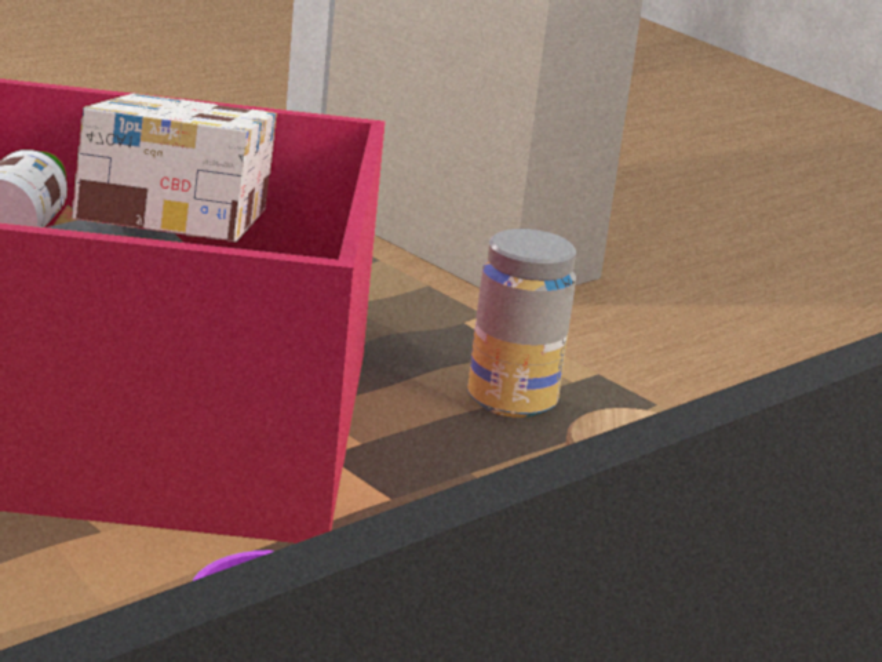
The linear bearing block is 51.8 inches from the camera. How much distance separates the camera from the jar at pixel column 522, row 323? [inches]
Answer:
44.7 inches
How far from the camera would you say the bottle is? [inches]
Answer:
40.9 inches
